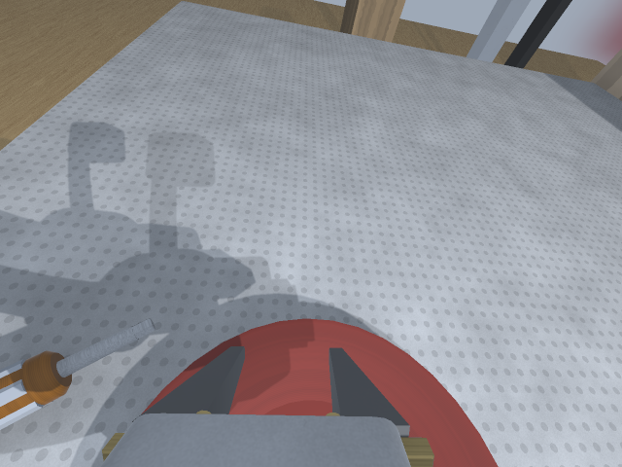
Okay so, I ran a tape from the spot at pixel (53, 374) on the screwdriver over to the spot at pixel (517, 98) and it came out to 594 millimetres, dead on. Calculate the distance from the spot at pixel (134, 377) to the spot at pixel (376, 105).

339 millimetres

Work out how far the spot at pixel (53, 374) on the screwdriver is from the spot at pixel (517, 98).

594 millimetres

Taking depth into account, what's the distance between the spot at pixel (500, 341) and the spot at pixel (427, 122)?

256 millimetres

